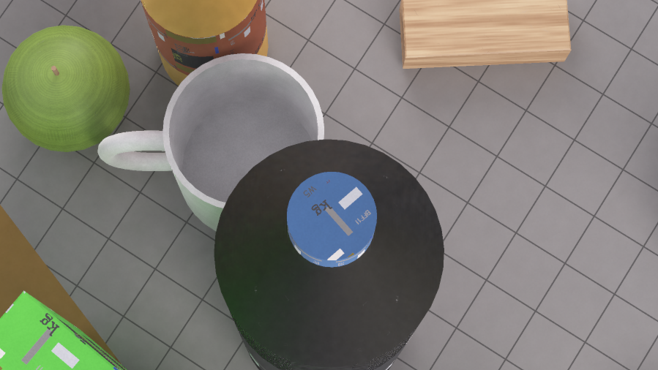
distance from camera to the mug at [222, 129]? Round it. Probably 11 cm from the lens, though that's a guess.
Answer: 83 cm, roughly.
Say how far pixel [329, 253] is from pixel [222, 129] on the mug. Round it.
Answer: I get 33 cm.
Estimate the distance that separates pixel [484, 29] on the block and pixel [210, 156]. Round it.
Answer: It's about 16 cm.
